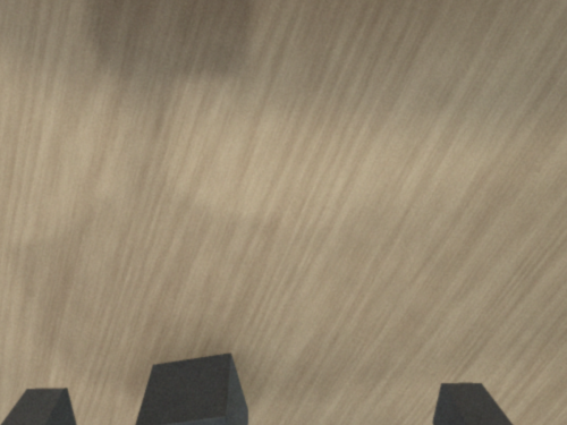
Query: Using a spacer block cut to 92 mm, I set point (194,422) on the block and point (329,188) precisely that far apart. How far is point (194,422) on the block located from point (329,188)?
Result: I get 92 mm.
